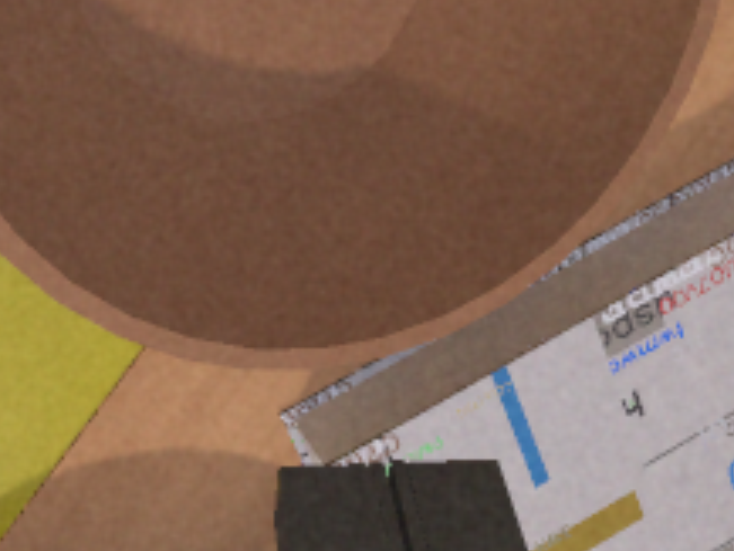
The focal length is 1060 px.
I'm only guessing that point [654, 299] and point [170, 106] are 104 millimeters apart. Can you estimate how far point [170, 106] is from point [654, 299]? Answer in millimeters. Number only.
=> 86
